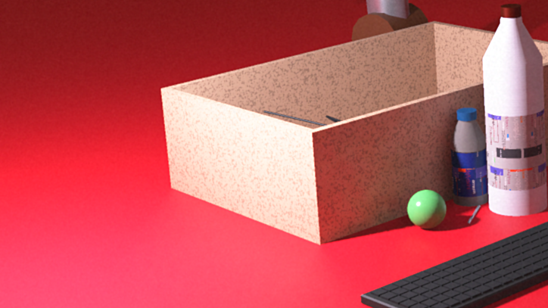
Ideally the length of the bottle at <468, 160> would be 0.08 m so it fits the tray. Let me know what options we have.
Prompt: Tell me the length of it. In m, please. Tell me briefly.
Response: The span of the bottle at <468, 160> along its longest direction is 0.15 m.

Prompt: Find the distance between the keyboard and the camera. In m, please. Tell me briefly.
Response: The keyboard is at a depth of 1.97 m.

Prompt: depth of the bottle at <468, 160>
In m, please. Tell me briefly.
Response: The distance between the lens and the bottle at <468, 160> is 2.25 m.

